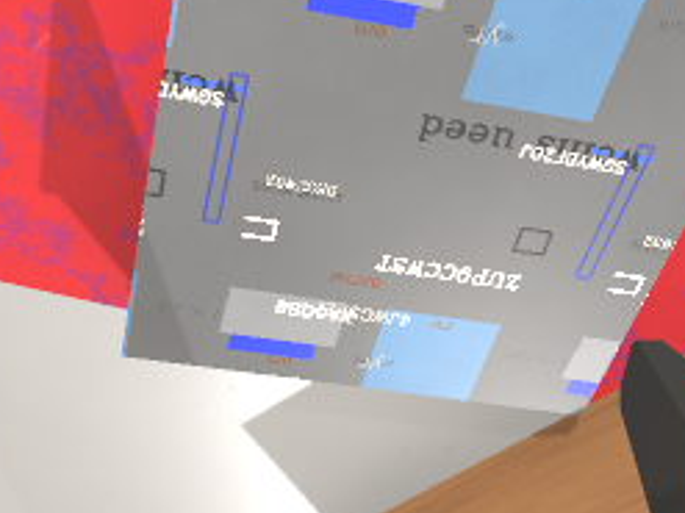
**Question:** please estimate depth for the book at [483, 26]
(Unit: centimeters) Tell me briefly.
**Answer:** Maybe 19 centimeters.

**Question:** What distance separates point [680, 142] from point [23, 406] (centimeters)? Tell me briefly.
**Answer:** About 19 centimeters apart.

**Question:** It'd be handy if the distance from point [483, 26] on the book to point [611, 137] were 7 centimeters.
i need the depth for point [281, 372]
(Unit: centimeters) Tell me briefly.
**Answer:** Roughly 24 centimeters from the viewpoint.

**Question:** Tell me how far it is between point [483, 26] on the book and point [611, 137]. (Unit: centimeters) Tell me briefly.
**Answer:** Just about 4 centimeters.

